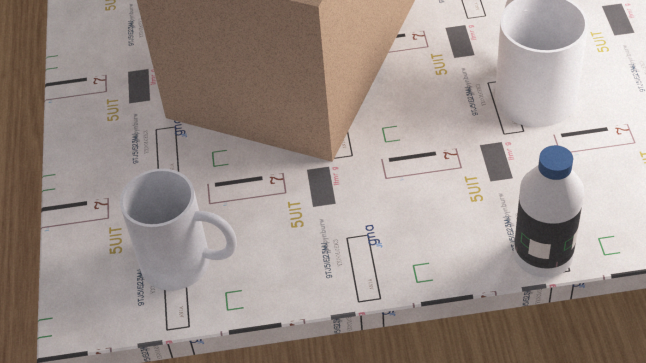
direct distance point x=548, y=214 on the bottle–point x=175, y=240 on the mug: 346 mm.
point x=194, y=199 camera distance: 1094 mm.
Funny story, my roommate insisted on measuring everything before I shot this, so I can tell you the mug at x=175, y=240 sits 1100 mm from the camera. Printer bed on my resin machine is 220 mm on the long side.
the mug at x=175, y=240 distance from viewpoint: 1100 mm.
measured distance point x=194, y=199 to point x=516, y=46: 365 mm.
